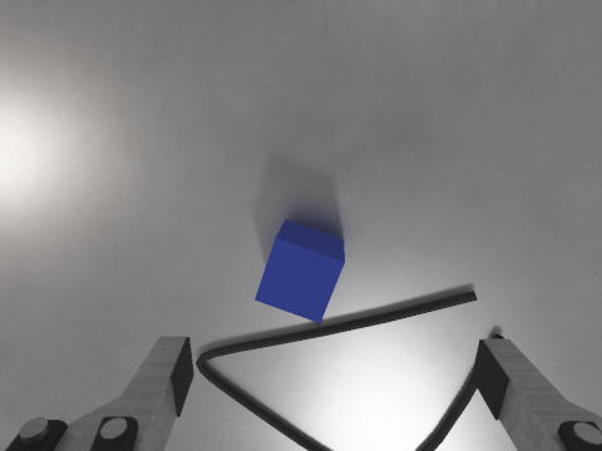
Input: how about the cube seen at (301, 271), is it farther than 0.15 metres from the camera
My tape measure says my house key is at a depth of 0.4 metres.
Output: Yes
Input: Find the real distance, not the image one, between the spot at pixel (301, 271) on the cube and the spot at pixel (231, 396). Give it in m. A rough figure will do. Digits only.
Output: 0.11
